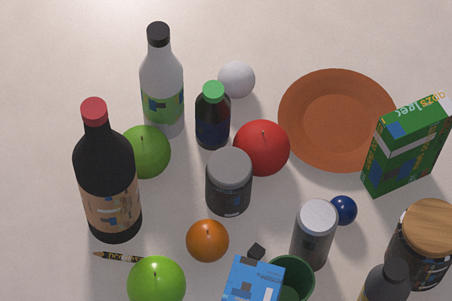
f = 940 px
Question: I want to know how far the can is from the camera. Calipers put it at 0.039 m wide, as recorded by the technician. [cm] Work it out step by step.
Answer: Physical span = 3.9 cm (from the question)
Endpoints: (294, 227), (332, 239)
Span in the image = √((332 - 294)² + (239 - 227)²) = 40 px
Distance = focal length × physical span / span in the image = 940 × 3.9 / 40 = 91.7 cm
